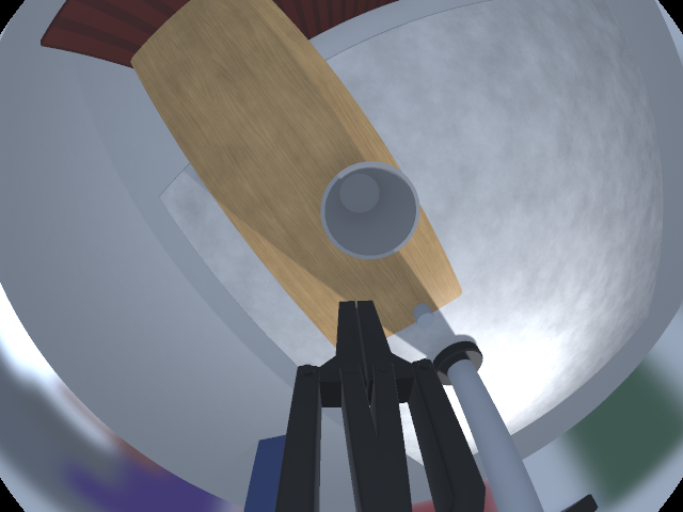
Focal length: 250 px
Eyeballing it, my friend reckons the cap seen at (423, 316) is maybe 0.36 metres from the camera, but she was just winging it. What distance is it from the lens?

0.314 metres.

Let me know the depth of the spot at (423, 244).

Depth: 0.304 metres.

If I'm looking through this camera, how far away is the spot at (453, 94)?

That's 0.237 metres.

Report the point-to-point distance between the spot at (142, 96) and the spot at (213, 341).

Roughly 1.252 metres.

